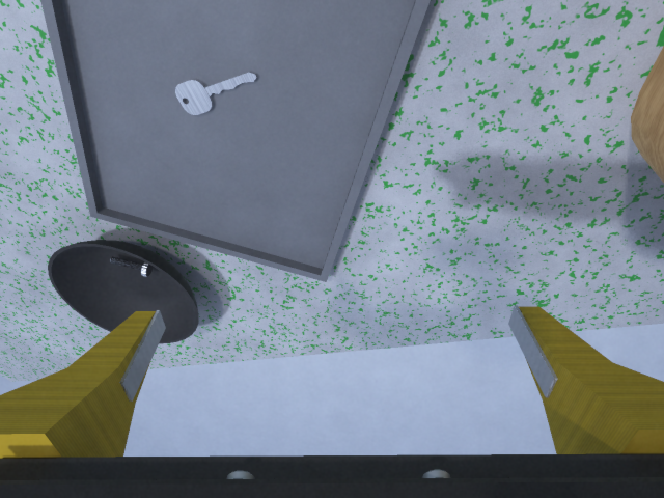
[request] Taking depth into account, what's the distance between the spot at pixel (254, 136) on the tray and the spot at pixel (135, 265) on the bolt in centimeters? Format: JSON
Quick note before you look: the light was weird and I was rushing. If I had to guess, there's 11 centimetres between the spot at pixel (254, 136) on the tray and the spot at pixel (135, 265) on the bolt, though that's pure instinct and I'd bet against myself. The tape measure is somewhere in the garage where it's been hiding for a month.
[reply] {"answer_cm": 17.8}
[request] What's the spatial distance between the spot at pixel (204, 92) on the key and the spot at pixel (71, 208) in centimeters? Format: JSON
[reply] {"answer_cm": 18}
